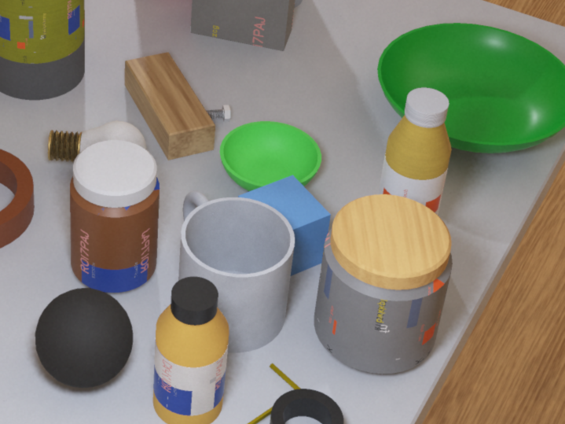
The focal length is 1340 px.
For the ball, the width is 6.4 cm.
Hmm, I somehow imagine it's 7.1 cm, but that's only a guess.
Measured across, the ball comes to 6.4 cm.
